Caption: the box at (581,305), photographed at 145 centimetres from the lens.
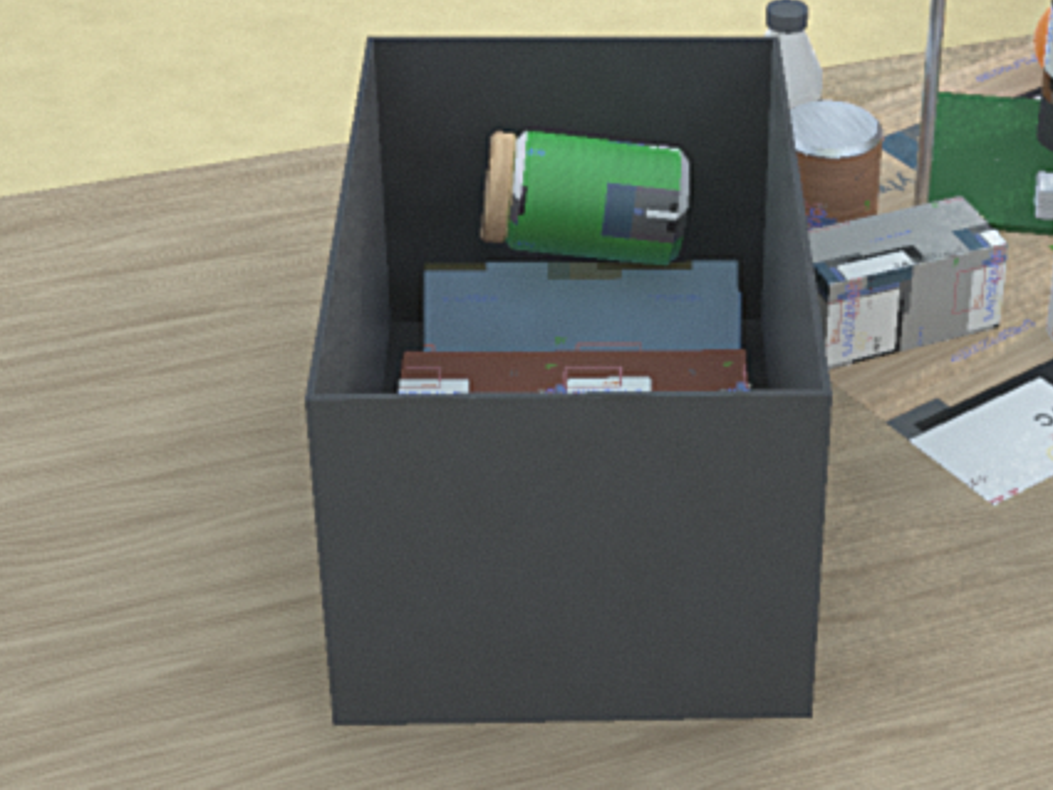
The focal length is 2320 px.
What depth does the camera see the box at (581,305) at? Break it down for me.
Distance = 145.0 cm (from the question)
So the depth is 145.0 cm.
